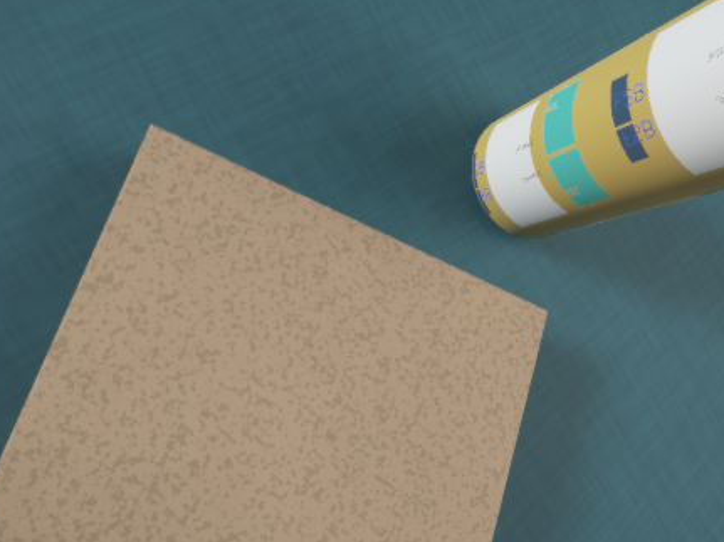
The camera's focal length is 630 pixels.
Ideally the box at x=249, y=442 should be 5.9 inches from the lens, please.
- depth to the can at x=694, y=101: 6.7 inches
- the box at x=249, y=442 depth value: 7 inches
